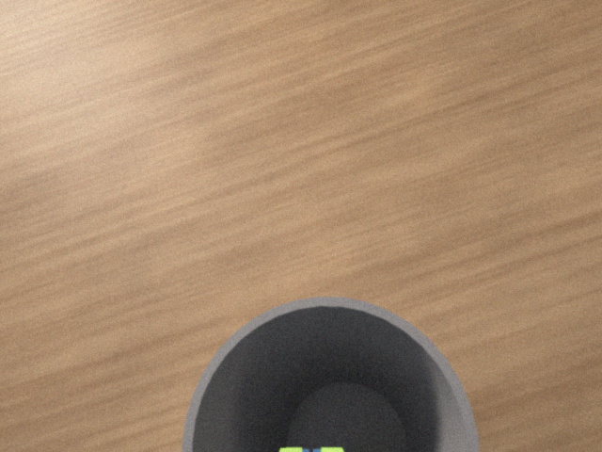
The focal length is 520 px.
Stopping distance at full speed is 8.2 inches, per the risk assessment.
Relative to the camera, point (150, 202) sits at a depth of 11.4 inches.
